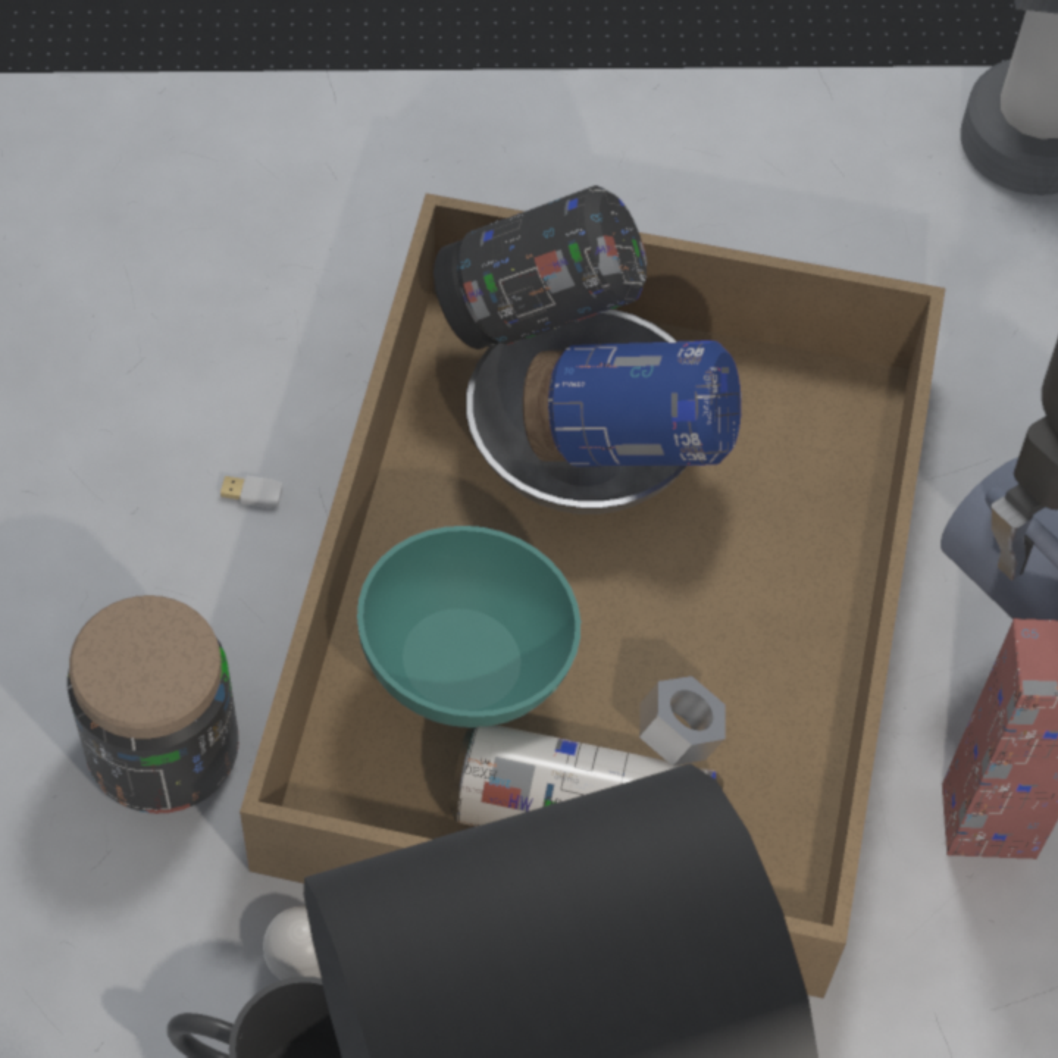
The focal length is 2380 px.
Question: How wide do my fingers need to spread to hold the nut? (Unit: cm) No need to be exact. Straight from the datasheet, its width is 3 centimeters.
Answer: 3

